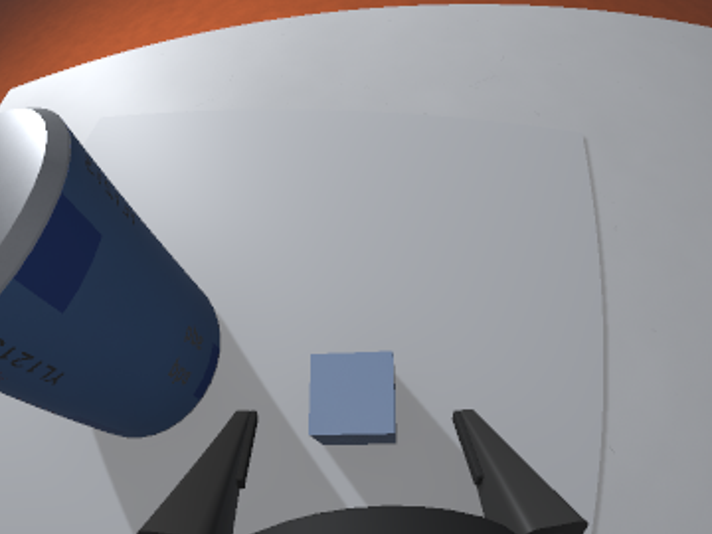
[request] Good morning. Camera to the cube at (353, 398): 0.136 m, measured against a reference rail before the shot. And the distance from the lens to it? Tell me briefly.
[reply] The cube at (353, 398) sits 0.136 m from the camera.
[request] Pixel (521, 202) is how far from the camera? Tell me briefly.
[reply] Pixel (521, 202) sits 0.195 m from the camera.
